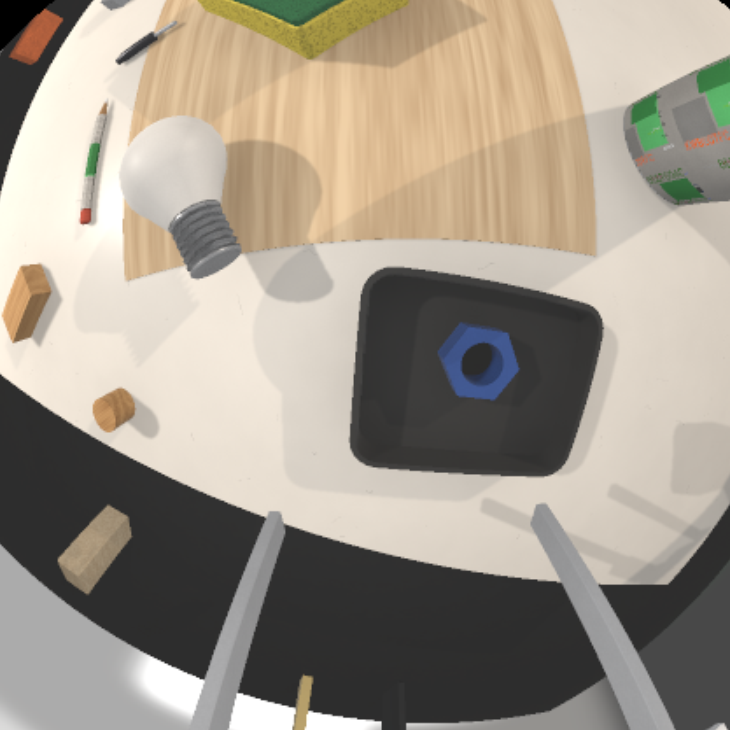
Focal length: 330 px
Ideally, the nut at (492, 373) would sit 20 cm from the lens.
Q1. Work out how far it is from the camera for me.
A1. ~14.8 cm

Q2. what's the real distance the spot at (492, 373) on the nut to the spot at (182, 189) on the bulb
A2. ~16.1 cm

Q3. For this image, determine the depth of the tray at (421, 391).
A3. ~16.3 cm

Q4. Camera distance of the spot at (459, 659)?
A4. ~164.1 cm

